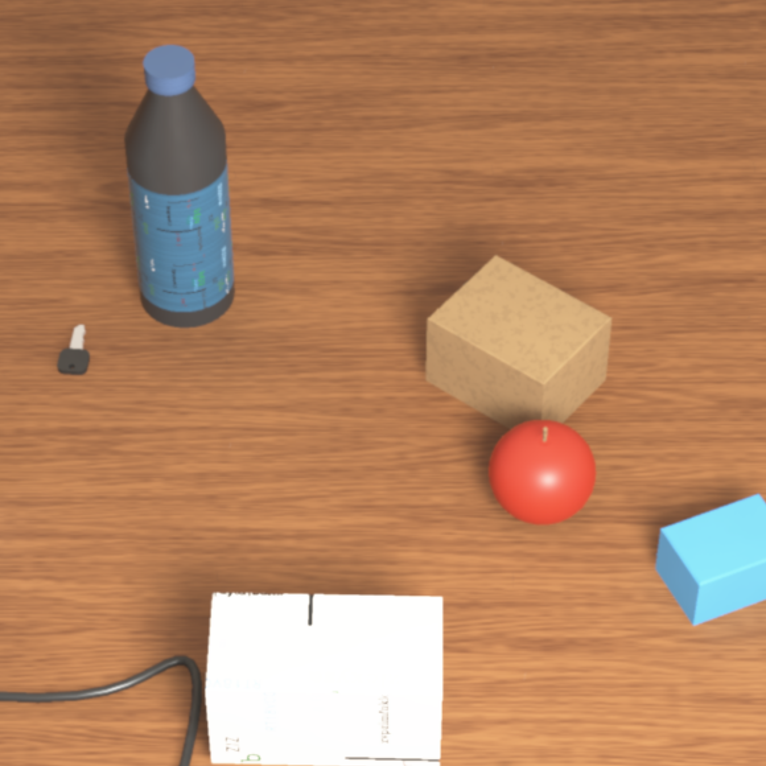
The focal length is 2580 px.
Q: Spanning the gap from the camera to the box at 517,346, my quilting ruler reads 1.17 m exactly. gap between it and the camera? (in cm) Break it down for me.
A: Distance from the camera ≈ 117.0 cm (from the question)
There's nothing to calculate: the depth is 117.0 cm.
